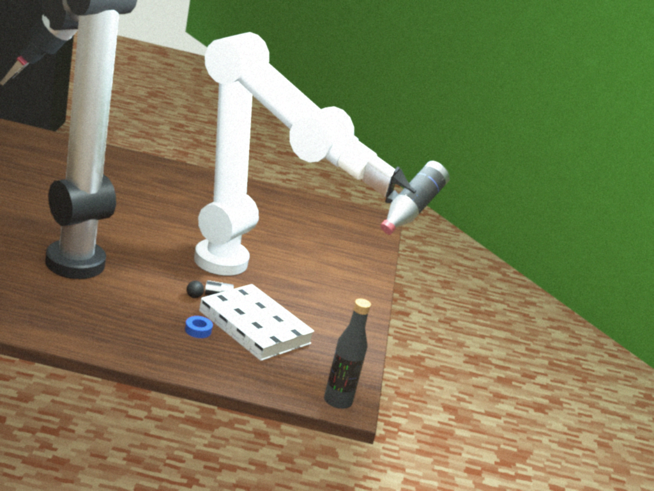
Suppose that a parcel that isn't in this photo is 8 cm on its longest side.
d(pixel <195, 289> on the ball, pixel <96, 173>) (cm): 33
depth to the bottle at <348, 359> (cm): 203
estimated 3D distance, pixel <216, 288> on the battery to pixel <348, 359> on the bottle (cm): 45
